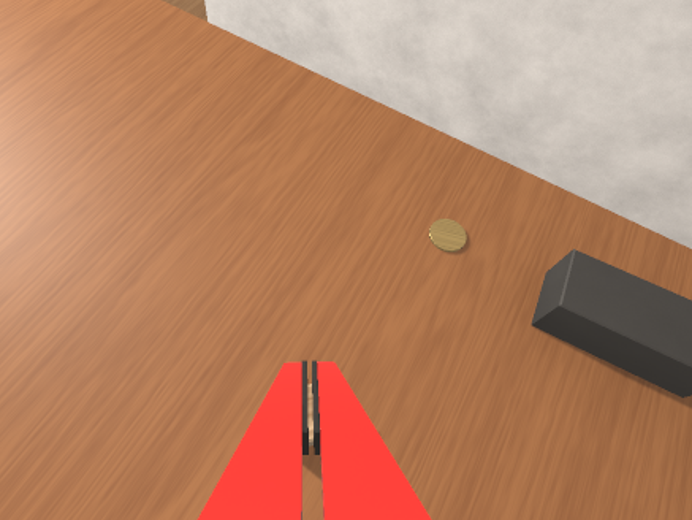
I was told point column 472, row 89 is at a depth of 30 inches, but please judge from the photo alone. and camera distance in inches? 25 inches
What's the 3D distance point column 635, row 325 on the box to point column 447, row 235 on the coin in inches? 4 inches
